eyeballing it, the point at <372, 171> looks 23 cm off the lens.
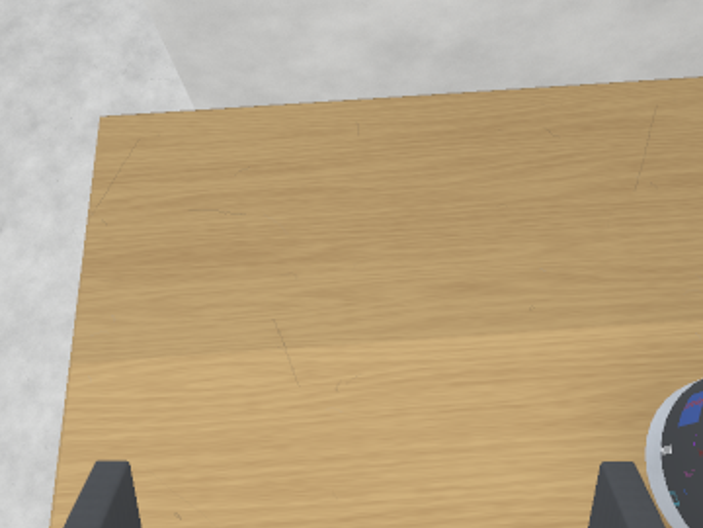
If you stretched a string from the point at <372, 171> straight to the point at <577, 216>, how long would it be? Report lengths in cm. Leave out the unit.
9
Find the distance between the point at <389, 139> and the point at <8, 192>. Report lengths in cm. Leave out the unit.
115
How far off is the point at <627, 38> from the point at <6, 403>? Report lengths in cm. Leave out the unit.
107
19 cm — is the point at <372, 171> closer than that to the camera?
No.
